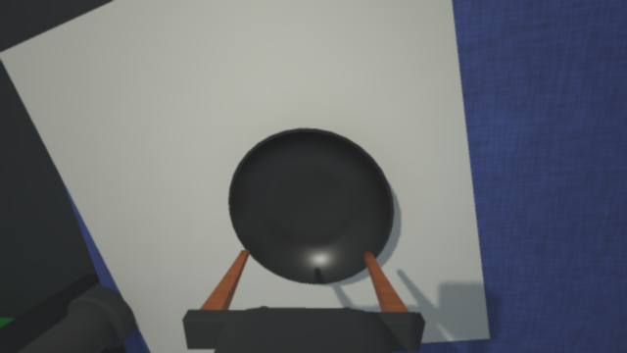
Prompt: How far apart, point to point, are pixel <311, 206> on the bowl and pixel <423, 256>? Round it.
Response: about 5 inches

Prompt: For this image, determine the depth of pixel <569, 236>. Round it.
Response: about 9 inches

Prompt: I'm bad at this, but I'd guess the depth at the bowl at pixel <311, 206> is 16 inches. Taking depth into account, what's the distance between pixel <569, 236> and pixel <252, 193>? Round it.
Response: about 12 inches

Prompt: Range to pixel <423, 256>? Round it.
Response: about 10 inches

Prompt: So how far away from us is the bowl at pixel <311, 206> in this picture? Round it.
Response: about 10 inches

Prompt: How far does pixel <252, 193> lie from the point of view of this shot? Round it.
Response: about 10 inches

